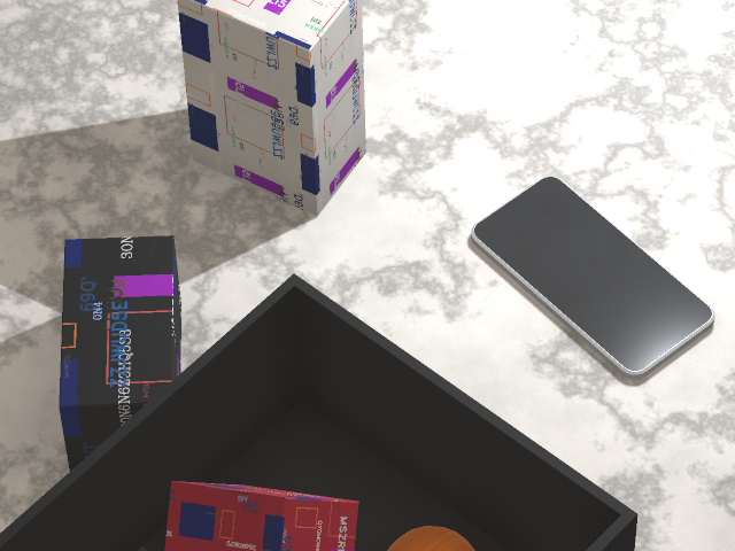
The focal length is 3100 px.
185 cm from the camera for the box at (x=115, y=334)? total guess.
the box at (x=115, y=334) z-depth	187 cm
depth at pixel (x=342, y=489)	188 cm
